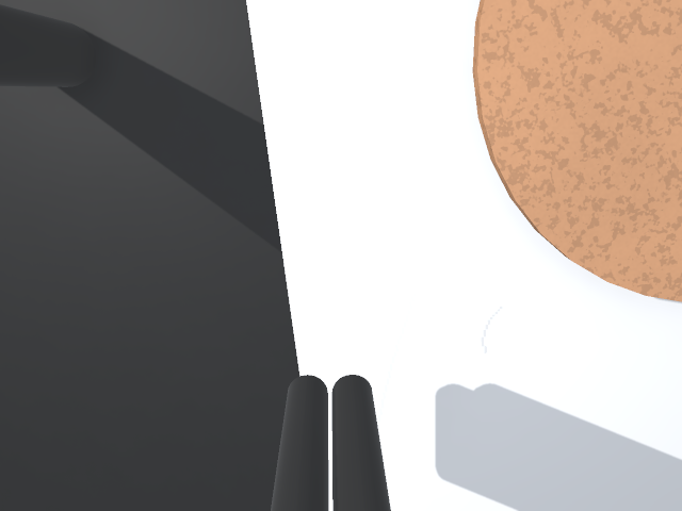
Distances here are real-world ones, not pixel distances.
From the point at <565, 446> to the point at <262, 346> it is 90.3 centimetres.
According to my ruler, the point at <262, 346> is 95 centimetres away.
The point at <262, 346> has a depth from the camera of 95 centimetres.
